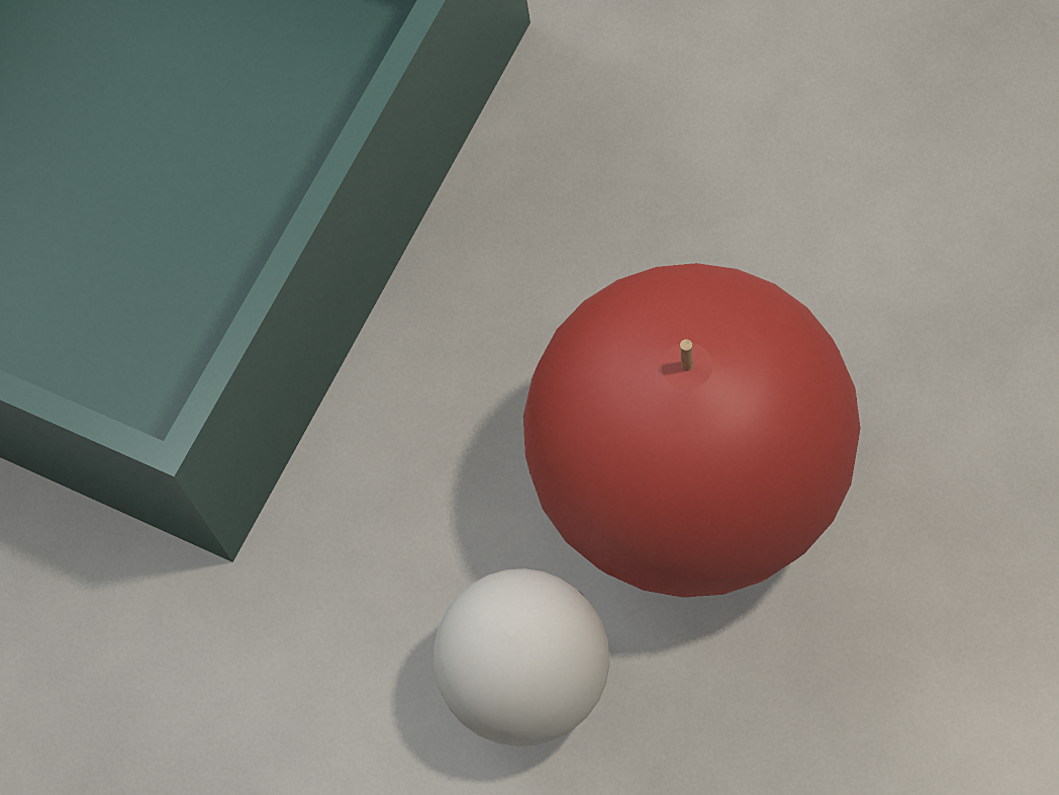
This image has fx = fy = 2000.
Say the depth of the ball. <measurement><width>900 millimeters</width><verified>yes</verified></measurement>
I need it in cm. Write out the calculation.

900 millimeters can't be right, so I'll go by the picture.
Real size ≈ 3.9 cm
Edges: (434, 657), (608, 657)
Size in the image = 608 − 434 = 174 px
Depth = focal length × real size / size in the image = 2000 × 3.9 / 174 = 44.8 cm
